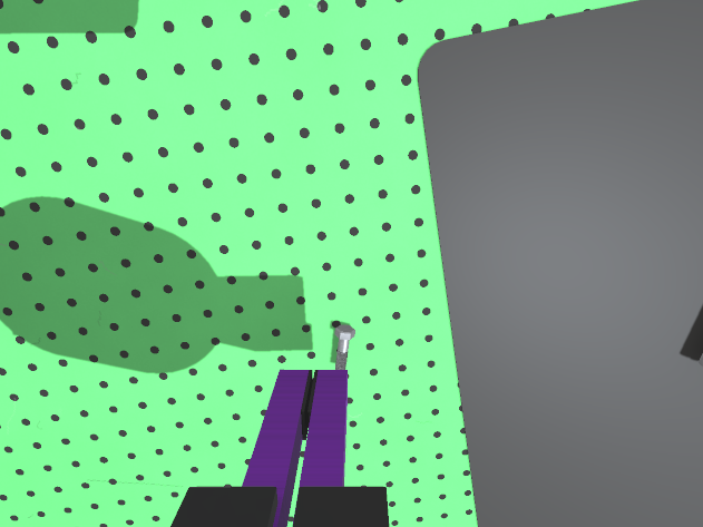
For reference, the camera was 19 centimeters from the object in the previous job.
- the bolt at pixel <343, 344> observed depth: 17 centimeters
